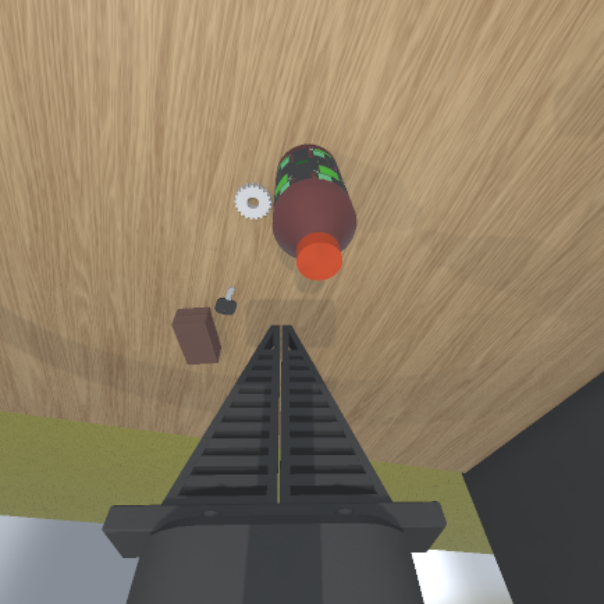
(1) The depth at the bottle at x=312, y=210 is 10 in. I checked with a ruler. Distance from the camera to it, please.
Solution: 10 in.
